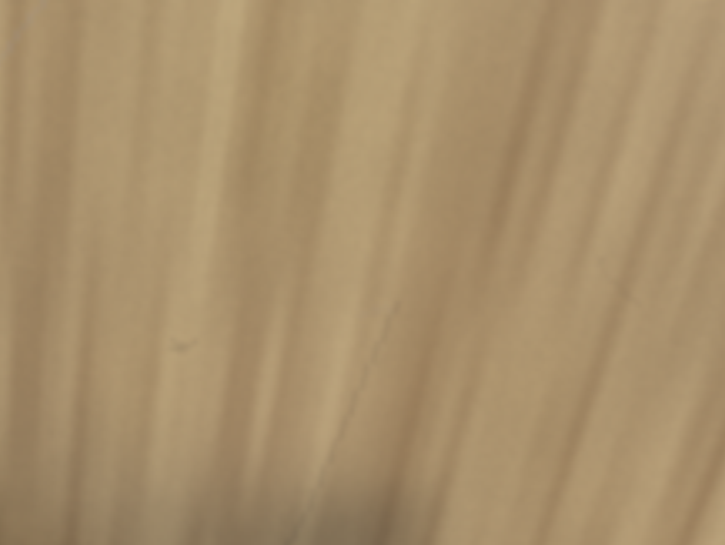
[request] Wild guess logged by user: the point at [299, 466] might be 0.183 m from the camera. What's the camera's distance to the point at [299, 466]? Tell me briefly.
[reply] 0.15 m from the camera.
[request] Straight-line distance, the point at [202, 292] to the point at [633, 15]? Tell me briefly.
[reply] Roughly 0.053 m.
